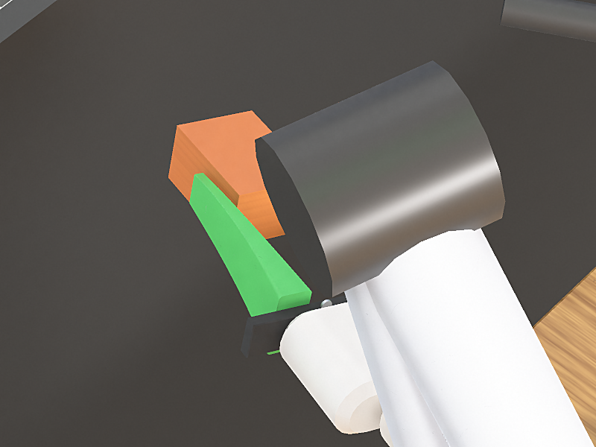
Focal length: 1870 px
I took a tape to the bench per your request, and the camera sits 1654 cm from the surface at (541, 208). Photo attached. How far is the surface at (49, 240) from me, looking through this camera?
approximately 1157 millimeters

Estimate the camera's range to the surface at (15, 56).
approximately 1042 millimeters

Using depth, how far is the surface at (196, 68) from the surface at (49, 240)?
approximately 141 millimeters

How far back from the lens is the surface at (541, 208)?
It looks closer to 1654 millimeters, so I'd double-check that 1654 cm.

